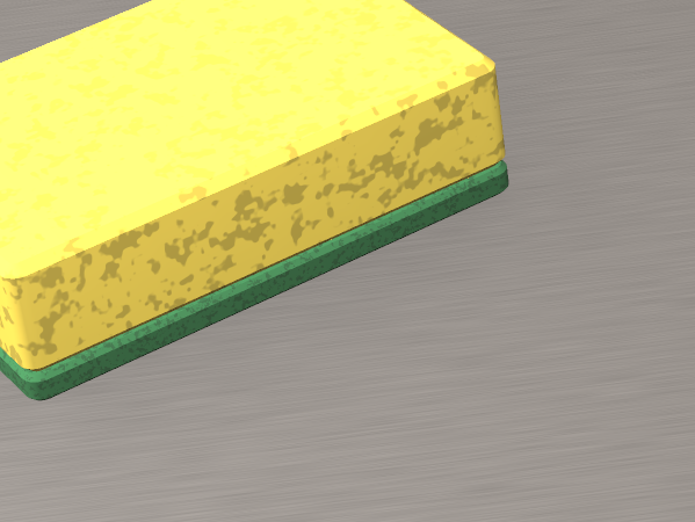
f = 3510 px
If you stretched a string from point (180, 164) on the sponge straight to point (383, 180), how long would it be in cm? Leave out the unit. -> 4.1
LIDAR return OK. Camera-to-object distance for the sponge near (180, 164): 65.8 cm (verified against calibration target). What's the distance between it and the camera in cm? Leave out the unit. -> 65.8
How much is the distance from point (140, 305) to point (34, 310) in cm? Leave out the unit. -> 2.3
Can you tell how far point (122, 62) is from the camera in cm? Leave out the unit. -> 69.2
